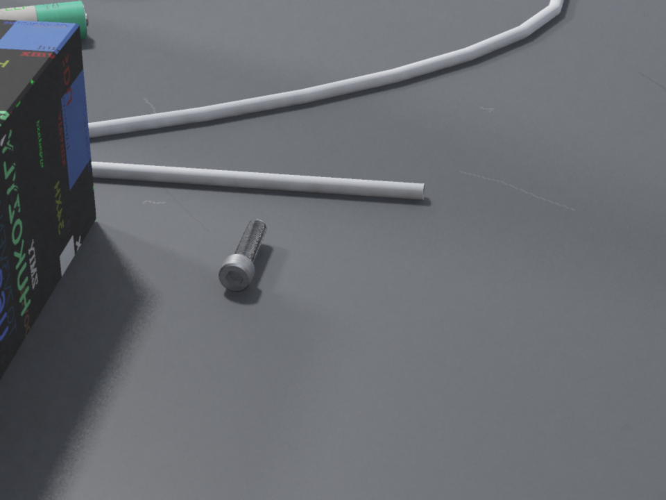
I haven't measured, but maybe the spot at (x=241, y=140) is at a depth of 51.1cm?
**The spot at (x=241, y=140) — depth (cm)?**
Roughly 54.4cm.

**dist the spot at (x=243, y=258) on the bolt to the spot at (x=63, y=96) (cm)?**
~6.7cm

